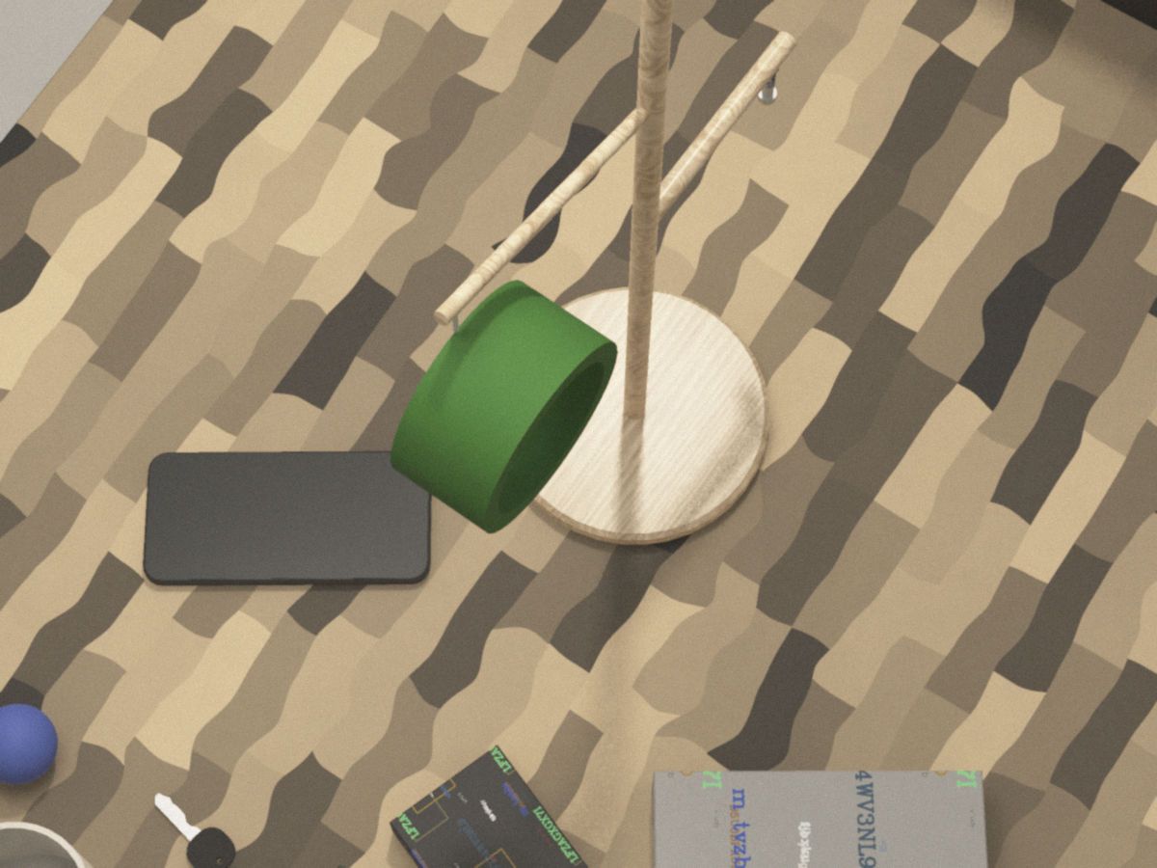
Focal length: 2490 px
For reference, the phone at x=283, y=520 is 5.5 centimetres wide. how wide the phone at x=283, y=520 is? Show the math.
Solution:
True span = 5.5 cm (as stated)
No estimate is needed, so the answer is 5.5 cm.
